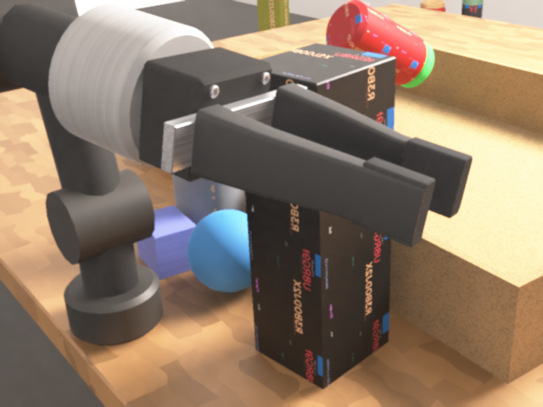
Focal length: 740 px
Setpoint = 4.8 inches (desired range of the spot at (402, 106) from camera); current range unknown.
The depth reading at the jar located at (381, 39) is 32.9 inches.
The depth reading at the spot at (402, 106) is 39.8 inches.
